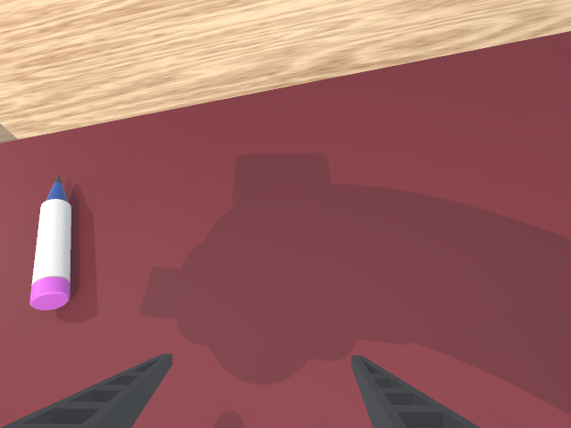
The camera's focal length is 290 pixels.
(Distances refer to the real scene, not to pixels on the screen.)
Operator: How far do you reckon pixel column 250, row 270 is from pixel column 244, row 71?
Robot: around 433 millimeters
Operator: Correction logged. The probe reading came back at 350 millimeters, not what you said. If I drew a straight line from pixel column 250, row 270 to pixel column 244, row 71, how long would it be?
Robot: 350 millimeters
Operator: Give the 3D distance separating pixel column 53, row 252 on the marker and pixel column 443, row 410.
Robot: around 179 millimeters
